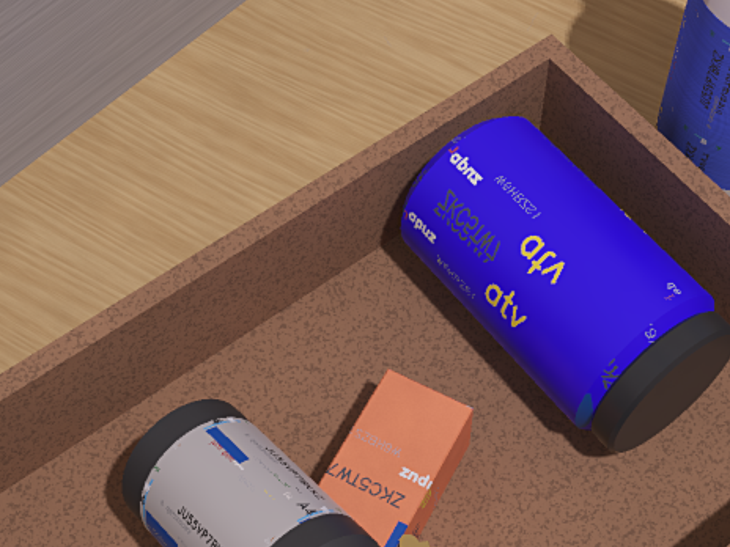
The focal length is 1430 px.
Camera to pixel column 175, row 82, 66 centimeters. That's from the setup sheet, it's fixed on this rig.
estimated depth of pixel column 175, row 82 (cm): 66
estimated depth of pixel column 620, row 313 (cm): 50.9
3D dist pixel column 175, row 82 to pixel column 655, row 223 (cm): 23
